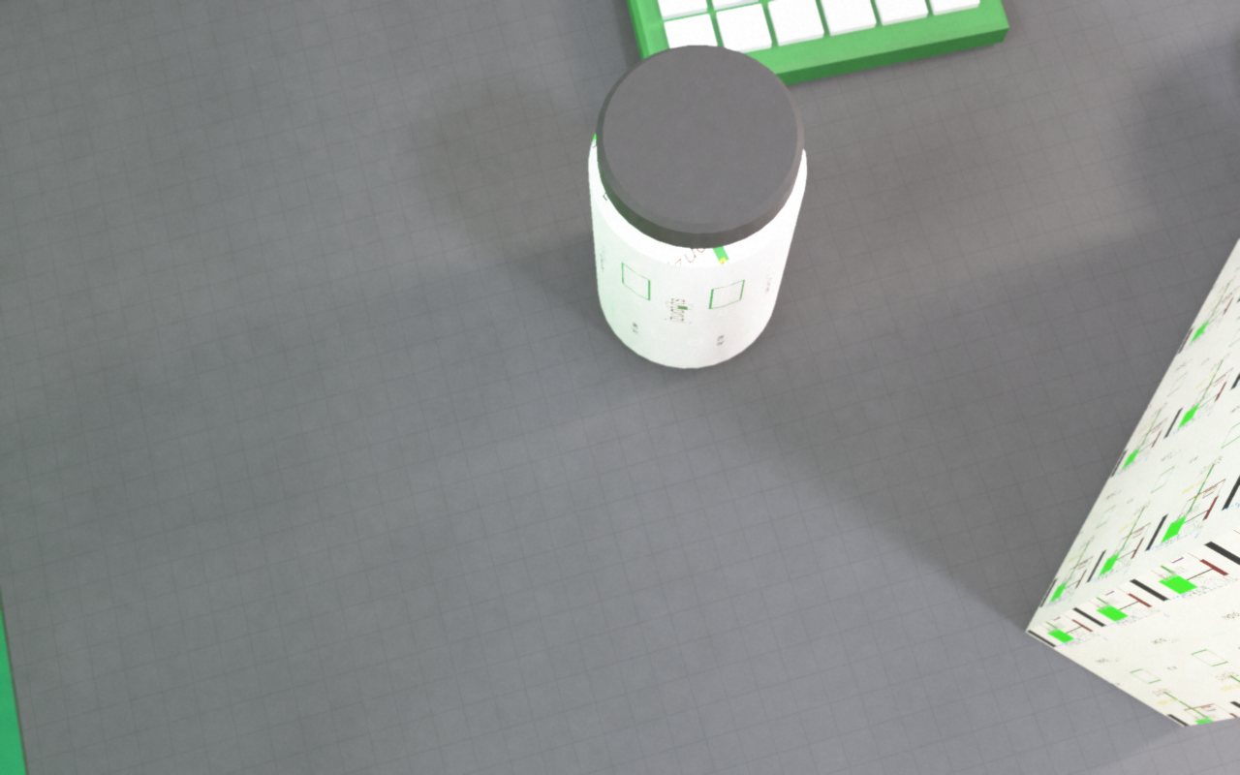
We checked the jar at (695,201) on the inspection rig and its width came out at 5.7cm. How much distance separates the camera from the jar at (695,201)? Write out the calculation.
Real size = 5.7 cm (given)
Opposite edges: (592, 206), (798, 206)
Size in pixels = 798 - 592 = 206 px
Focal length ≈ 1430 px
Depth = focal length × real size / size in pixels = 1430 × 5.7 / 206 = 39.6 cm
